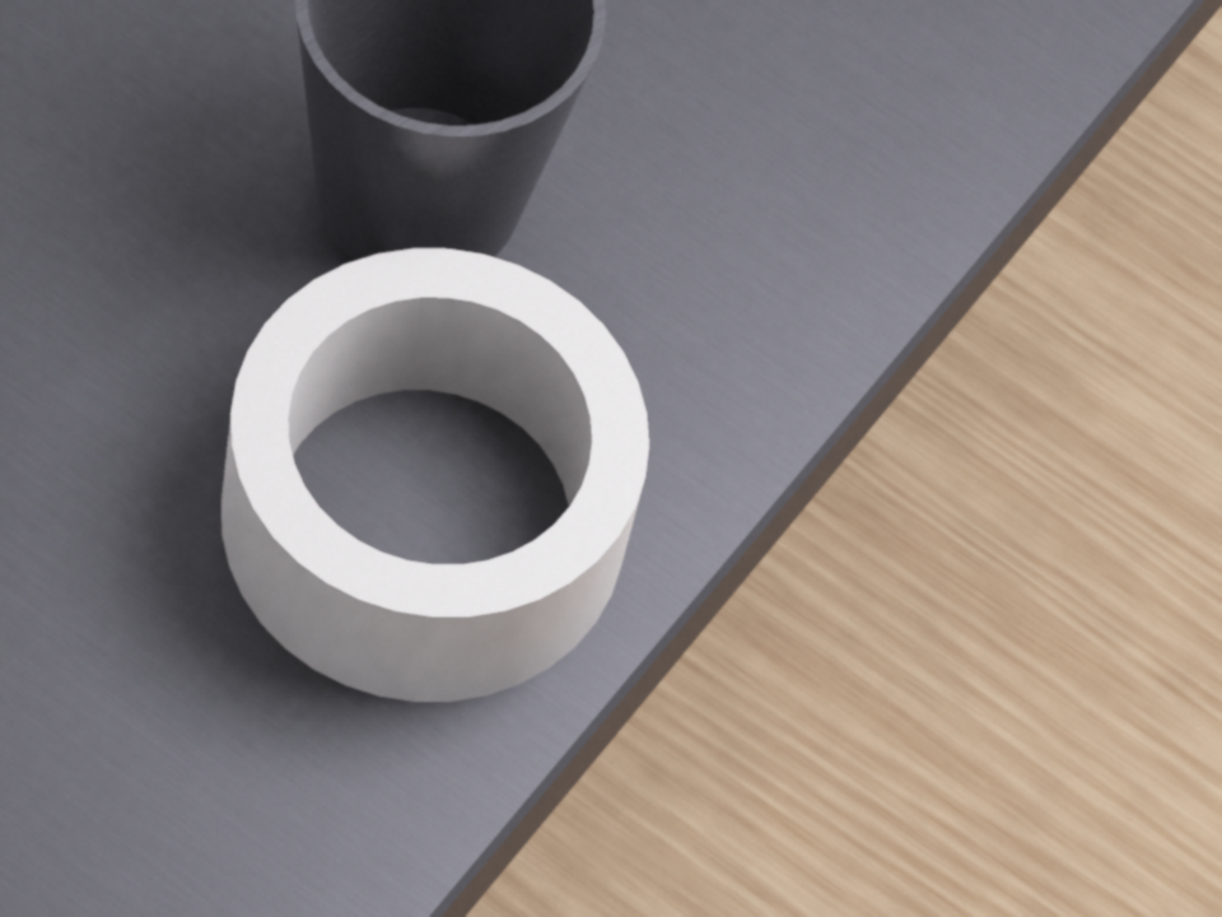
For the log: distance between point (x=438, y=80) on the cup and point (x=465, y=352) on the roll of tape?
9 centimeters
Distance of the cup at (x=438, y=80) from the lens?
132 centimeters
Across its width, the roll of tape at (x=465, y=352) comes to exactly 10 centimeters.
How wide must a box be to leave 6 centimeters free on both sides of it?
22 centimeters
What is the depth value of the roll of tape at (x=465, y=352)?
126 centimeters
